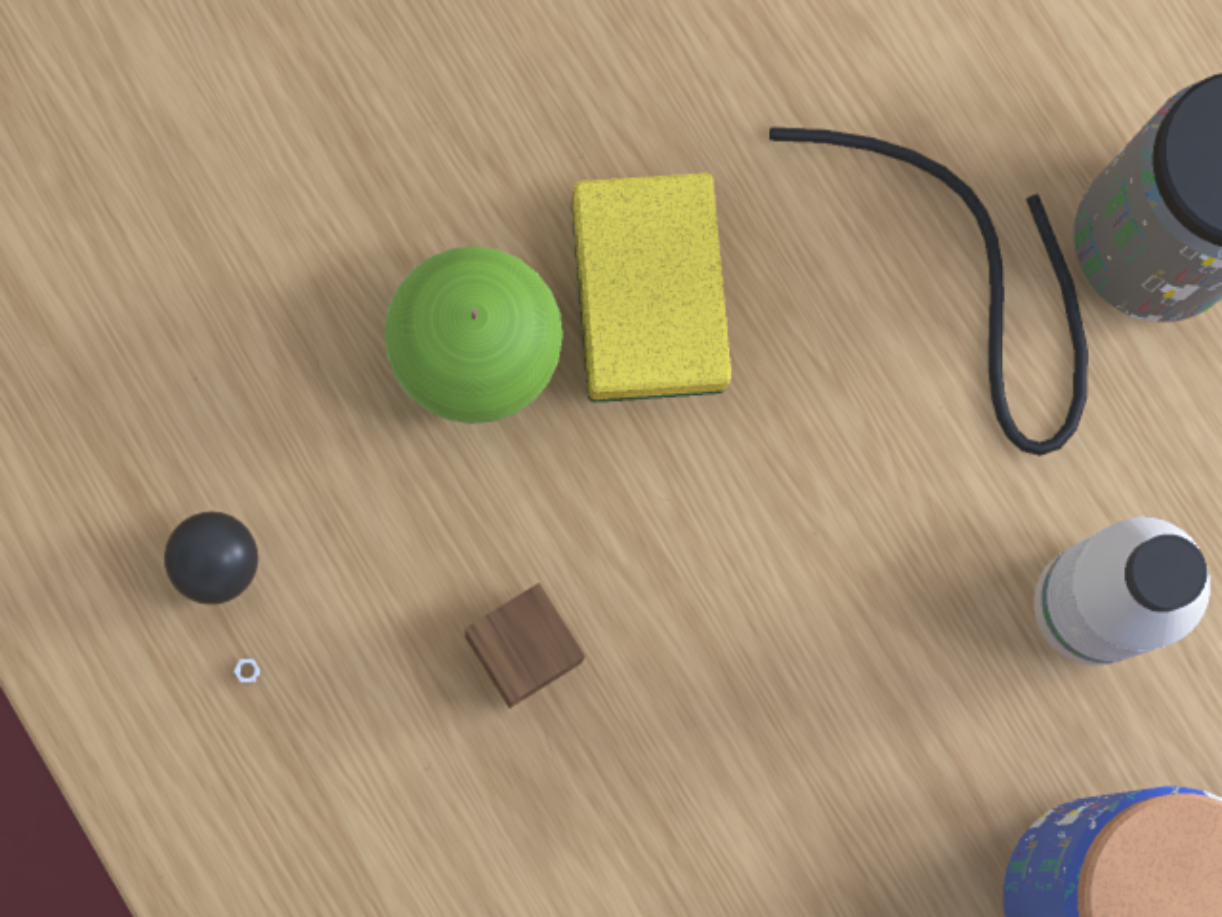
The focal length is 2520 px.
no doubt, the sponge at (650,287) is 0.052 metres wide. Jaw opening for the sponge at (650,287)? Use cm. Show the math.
True size ≈ 5.2 cm (given)
Answer: 5.2 cm
